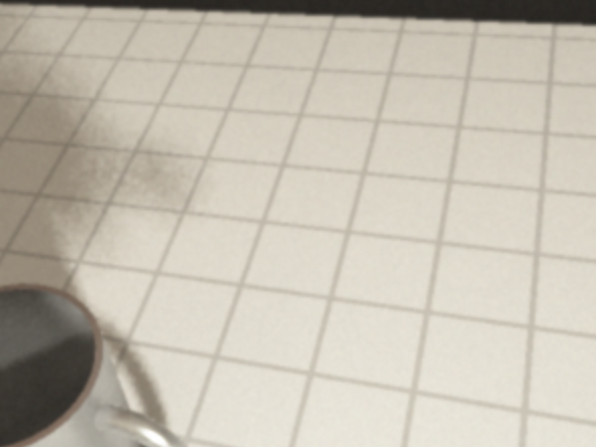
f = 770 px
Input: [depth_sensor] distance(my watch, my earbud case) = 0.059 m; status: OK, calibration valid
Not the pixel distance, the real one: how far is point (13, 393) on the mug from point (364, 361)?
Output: Straight line: 0.172 m.
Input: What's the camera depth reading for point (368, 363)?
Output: 0.382 m.
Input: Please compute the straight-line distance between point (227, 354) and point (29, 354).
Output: Somewhere around 0.101 m.
